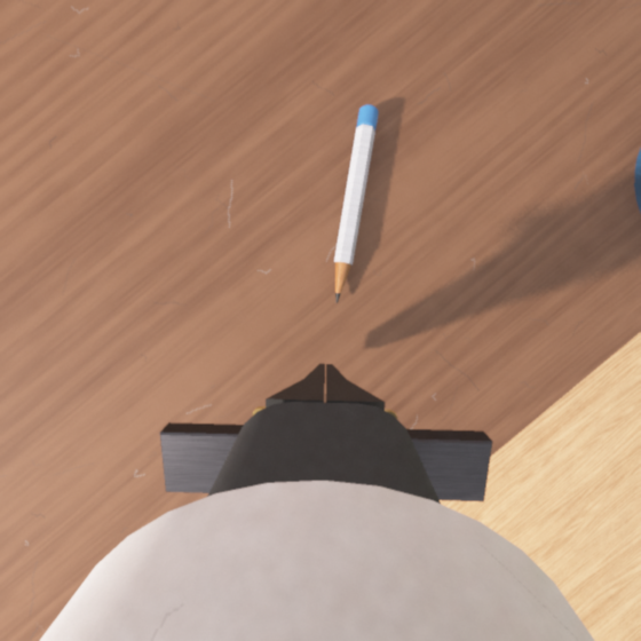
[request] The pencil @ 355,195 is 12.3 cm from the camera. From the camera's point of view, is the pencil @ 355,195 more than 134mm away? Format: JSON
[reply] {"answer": false}
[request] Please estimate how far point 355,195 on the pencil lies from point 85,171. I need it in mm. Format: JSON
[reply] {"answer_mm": 108}
